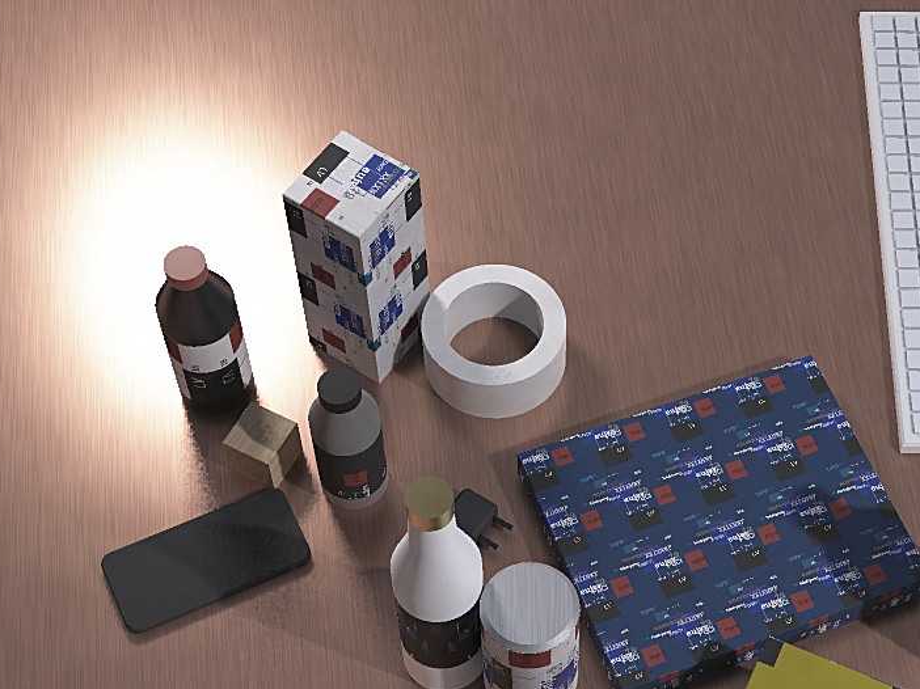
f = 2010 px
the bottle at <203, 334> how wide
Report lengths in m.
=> approximately 0.06 m
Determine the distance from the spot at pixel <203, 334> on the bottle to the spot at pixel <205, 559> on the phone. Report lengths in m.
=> approximately 0.16 m
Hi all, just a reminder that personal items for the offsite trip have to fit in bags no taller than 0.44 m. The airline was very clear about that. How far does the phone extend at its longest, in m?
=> approximately 0.14 m
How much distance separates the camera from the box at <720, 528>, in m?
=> approximately 1.46 m
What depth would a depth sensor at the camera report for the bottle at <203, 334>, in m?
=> approximately 1.44 m
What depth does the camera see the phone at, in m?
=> approximately 1.46 m
